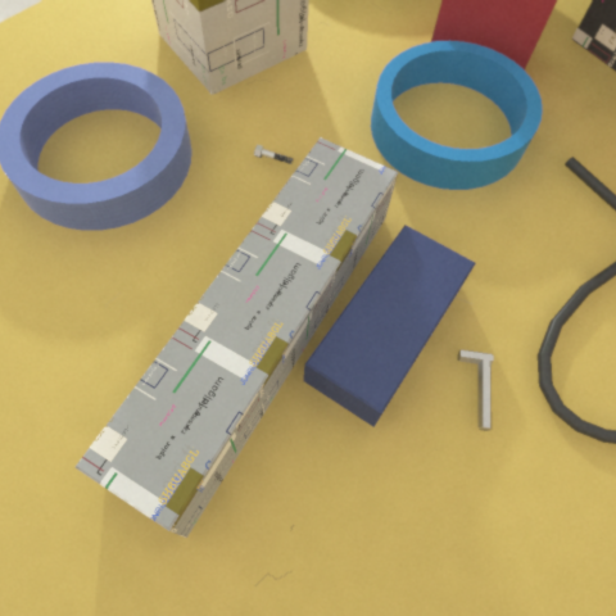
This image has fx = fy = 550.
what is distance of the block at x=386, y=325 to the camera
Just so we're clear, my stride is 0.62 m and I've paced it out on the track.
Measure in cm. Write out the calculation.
Actual span ≈ 9.1 cm
Opposite edges: (335, 401), (435, 241)
Span in the image = √((435 − 335)² + (401 − 241)²) = 189 px
Distance from the camera = focal length × actual span / span in the image = 550 × 9.1 / 189 = 26.5 cm
